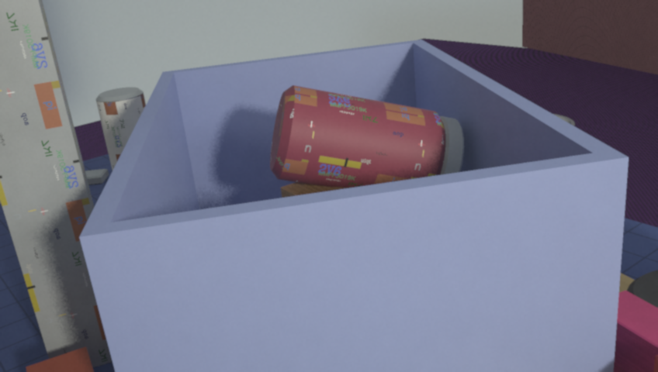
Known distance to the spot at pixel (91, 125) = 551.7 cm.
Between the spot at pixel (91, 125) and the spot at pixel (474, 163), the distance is 536.1 cm.
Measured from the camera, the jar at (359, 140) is 57.4 cm away.
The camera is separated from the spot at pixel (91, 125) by 551.7 cm.
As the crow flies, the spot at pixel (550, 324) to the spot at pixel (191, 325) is 22 cm.
